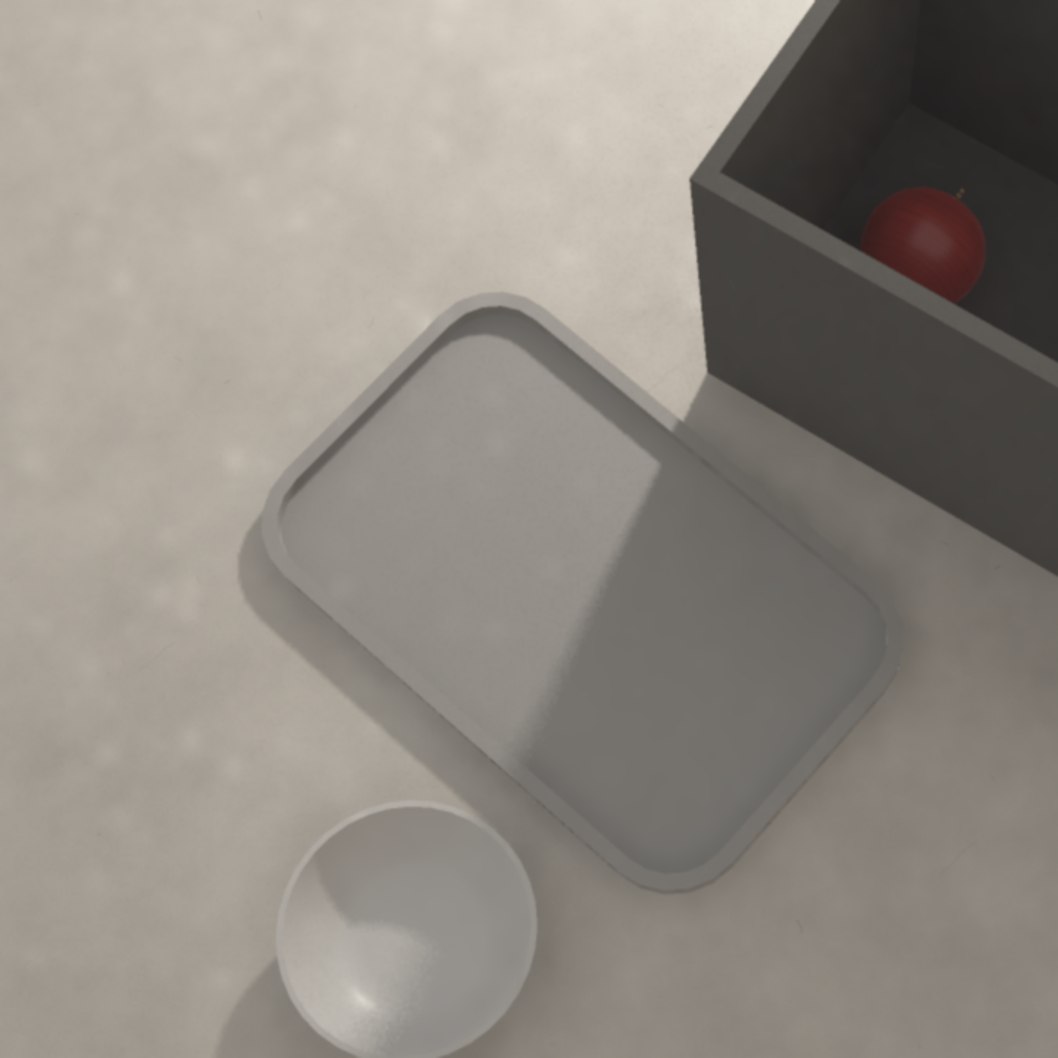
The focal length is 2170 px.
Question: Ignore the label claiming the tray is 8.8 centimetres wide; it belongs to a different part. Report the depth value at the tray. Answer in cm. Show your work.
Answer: Physical span ≈ 19.2 cm
Endpoints: (456, 728), (708, 443)
Apparent span = √((708 - 456)² + (728 - 443)²) = 380 px
Distance = focal length × physical span / apparent span = 2170 × 19.2 / 380 = 109.6 cm
